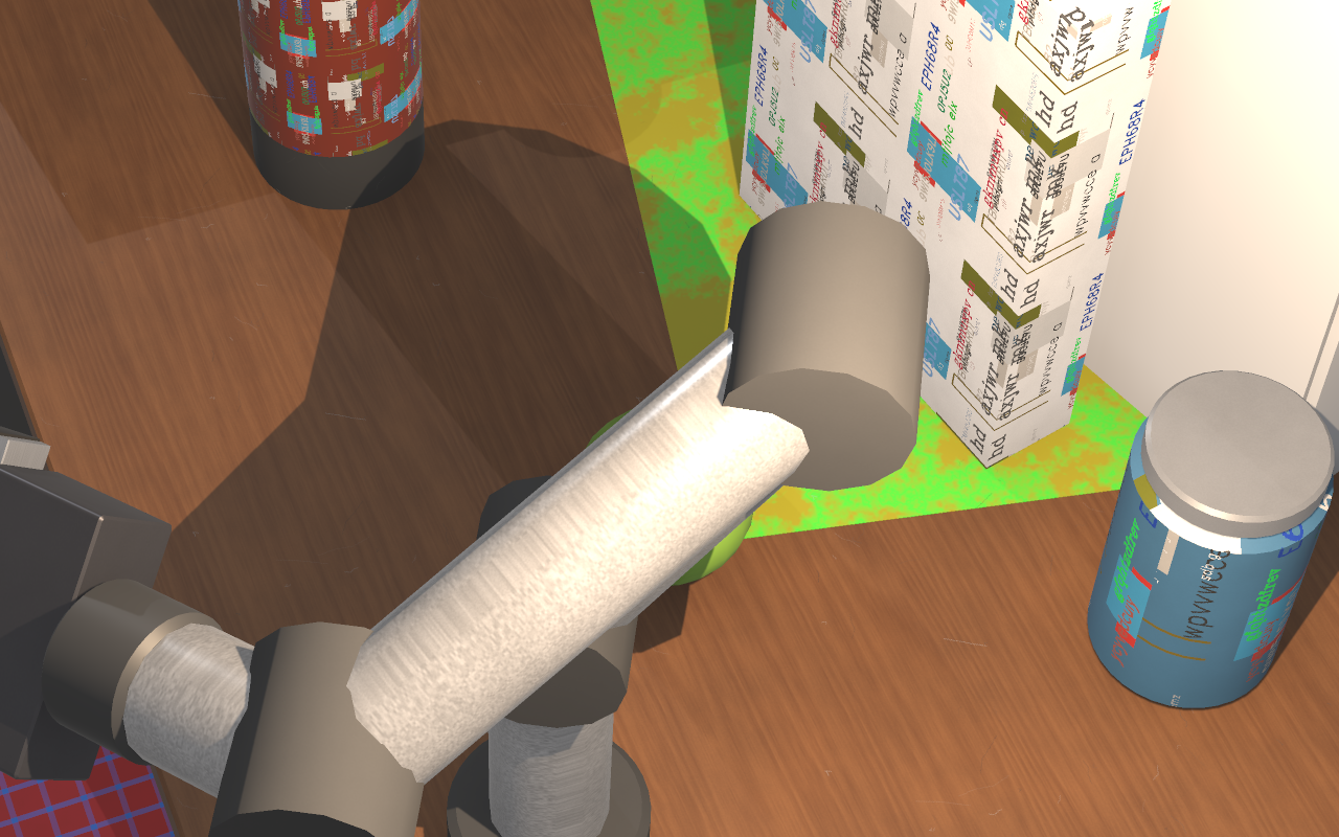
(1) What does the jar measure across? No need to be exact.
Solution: 8 cm
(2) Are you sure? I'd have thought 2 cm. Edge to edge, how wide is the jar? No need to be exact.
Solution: 8 cm
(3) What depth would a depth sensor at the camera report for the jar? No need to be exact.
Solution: 128 cm
